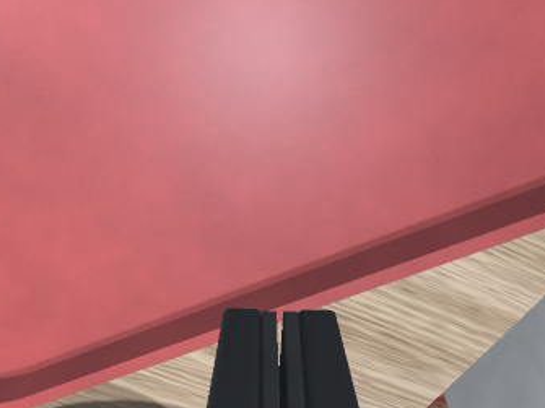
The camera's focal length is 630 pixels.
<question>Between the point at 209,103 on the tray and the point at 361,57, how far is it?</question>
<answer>In the real scene, the point at 209,103 on the tray and the point at 361,57 are separated by 48 mm, point to point.</answer>
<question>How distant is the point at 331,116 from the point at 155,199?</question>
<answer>The vector from the point at 155,199 to the point at 331,116 has a length of 66 mm.</answer>
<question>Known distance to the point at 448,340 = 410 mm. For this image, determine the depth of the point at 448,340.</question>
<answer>The distance between the lens and the point at 448,340 is 410 mm.</answer>
